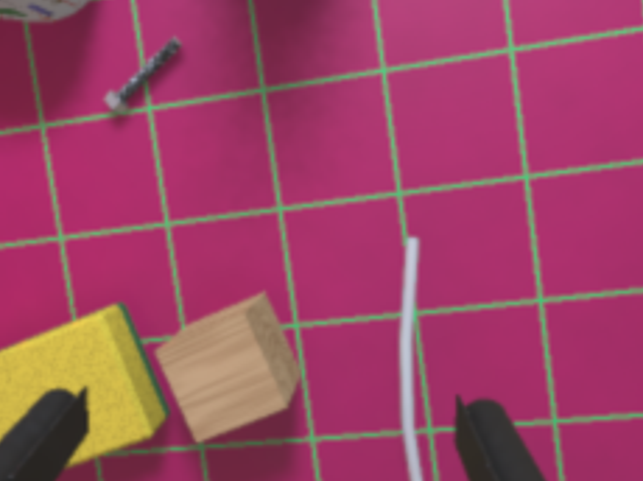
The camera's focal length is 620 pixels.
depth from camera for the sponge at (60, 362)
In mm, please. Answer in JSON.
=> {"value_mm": 281}
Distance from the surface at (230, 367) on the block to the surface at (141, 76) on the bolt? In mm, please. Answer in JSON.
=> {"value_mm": 137}
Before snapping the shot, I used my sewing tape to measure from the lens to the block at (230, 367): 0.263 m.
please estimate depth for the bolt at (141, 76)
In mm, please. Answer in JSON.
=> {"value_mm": 287}
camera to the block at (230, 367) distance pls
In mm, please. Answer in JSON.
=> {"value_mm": 263}
